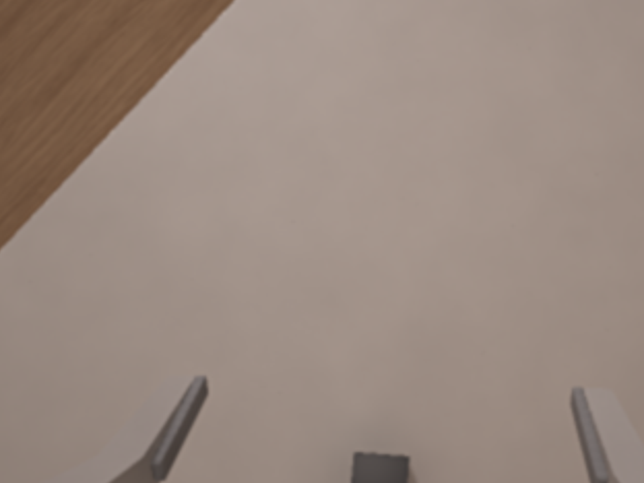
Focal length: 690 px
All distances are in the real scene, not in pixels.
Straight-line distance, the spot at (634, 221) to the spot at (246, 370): 11.4 in.
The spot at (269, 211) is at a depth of 19.2 in.
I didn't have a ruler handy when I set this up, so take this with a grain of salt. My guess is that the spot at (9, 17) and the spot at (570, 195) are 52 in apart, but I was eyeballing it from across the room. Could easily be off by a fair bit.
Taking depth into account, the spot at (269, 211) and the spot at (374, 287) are 3.6 in apart.
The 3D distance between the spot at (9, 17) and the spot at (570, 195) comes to 48.8 in.
